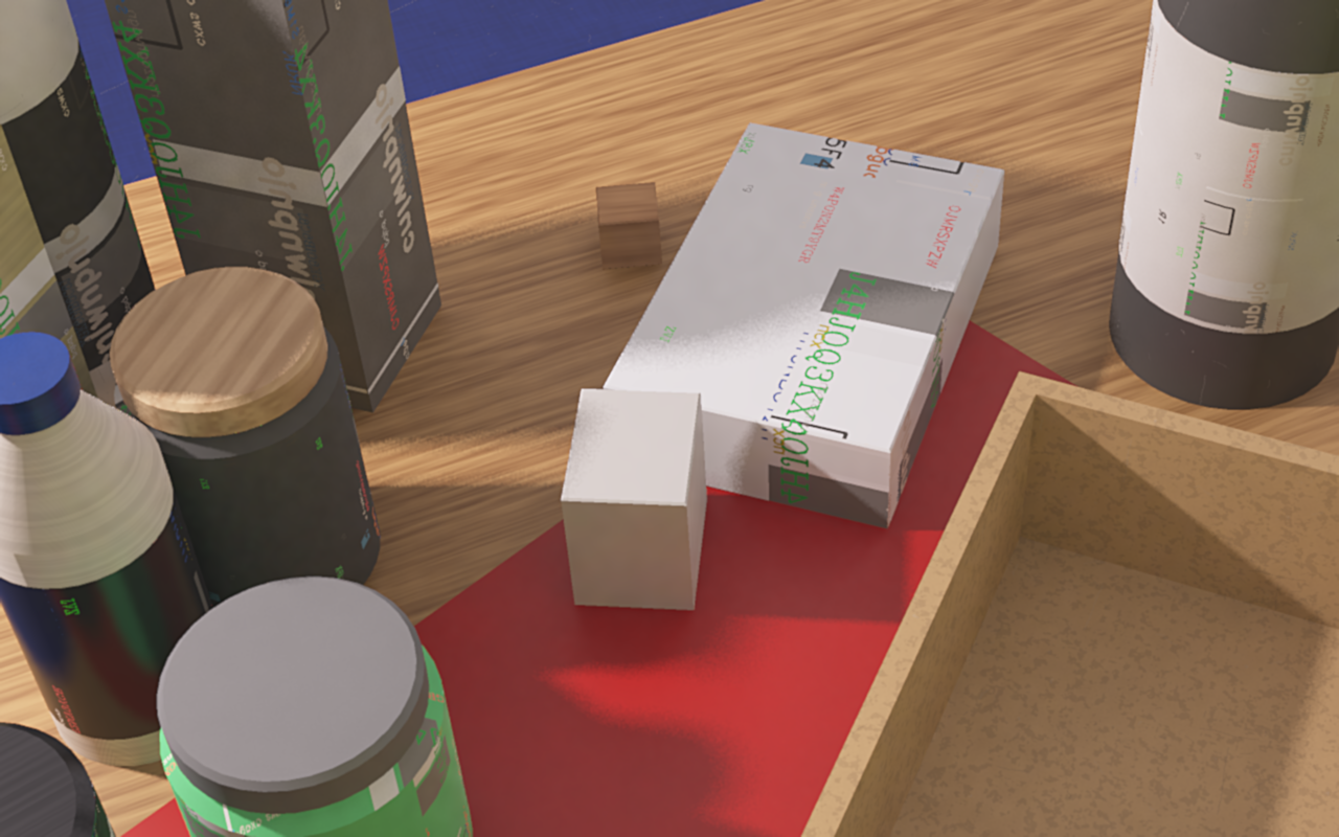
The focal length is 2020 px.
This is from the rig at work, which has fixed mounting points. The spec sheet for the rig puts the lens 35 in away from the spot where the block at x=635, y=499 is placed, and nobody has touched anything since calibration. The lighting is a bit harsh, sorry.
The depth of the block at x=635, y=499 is 35 in.
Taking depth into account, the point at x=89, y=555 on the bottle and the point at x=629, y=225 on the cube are 15.4 in apart.
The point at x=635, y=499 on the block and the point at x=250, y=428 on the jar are 6.6 in apart.
